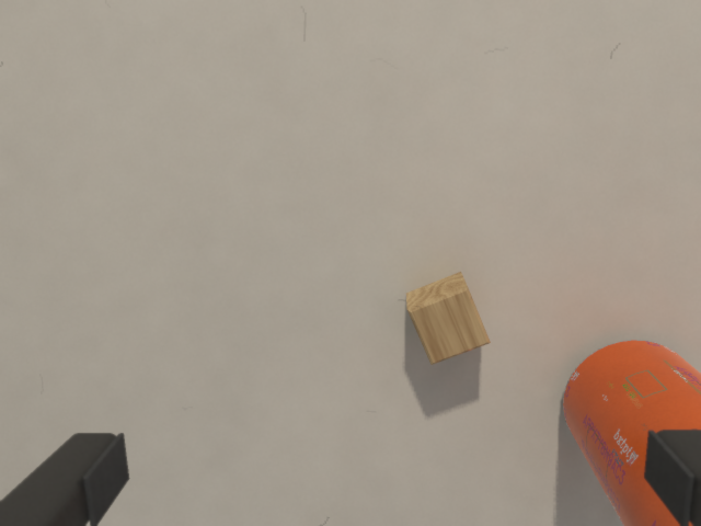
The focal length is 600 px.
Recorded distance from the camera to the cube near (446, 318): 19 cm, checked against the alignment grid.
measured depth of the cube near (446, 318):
19 cm
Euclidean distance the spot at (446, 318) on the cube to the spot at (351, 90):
8 cm
